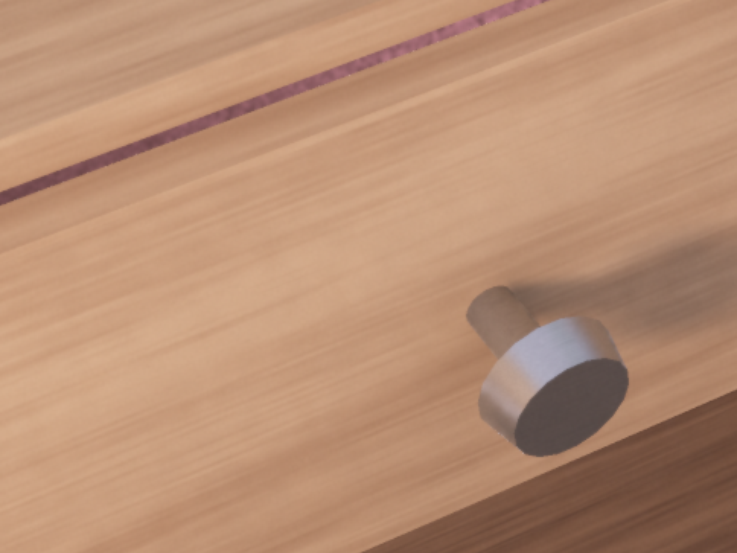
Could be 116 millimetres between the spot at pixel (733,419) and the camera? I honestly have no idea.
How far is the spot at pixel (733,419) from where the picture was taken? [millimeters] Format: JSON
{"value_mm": 651}

